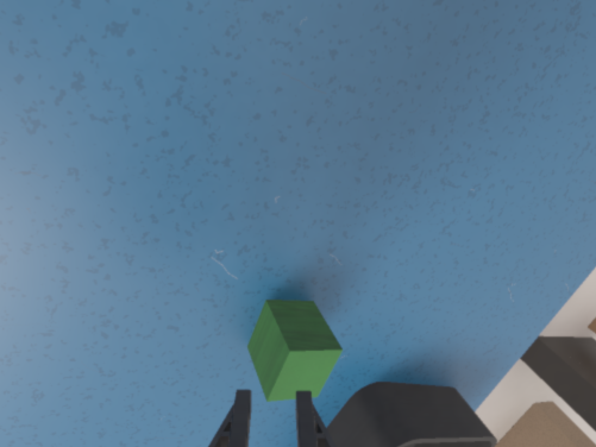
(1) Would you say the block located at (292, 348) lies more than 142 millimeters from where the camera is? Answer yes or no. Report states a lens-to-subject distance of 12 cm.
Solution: no
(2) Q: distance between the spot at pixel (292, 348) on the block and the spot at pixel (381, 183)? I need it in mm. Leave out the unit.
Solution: 58
